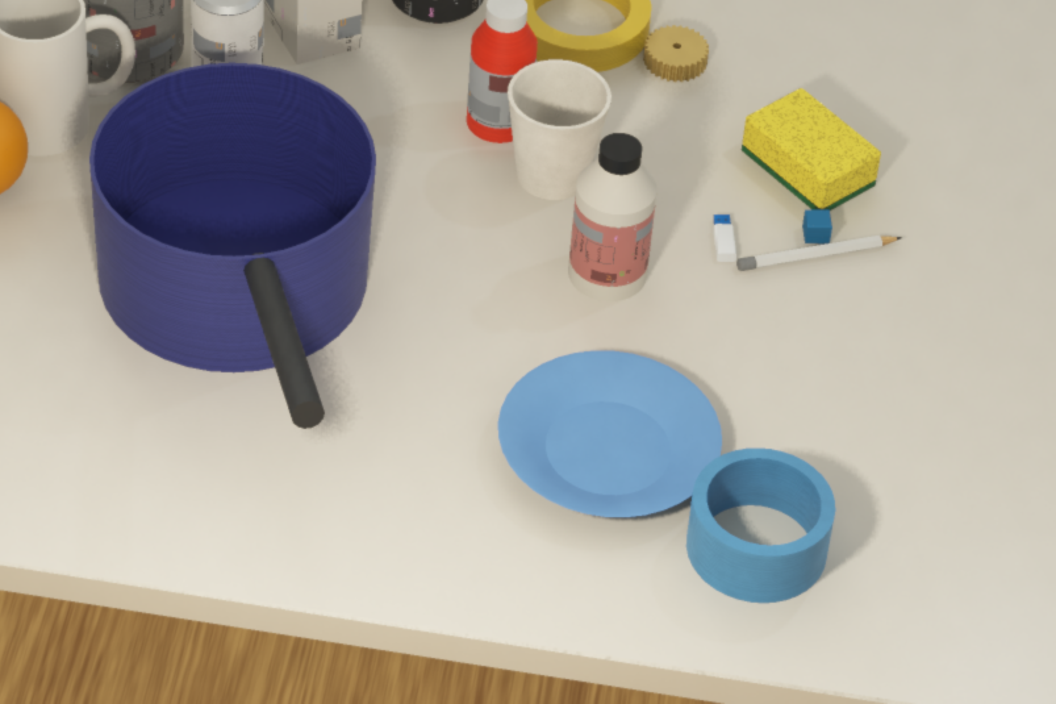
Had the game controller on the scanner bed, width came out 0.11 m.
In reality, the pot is 0.21 m wide.
